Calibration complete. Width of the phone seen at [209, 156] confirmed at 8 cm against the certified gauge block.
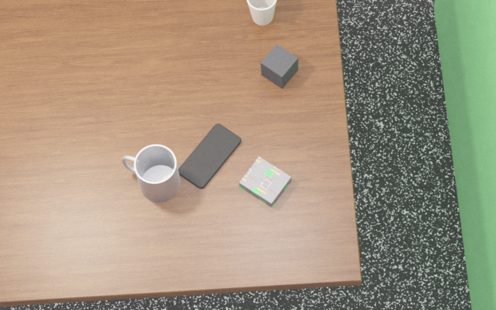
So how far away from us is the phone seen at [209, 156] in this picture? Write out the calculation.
True size ~ 8.0 cm (your figure)
Endpoints: (197, 146), (221, 166)
Size in the image = sqrt((221 - 197)**2 + (166 - 146)**2) = 31 px
Focal length ~ 1280 px
Depth = focal length * true size / size in the image = 1280 * 8.0 / 31 = 330.3 cm
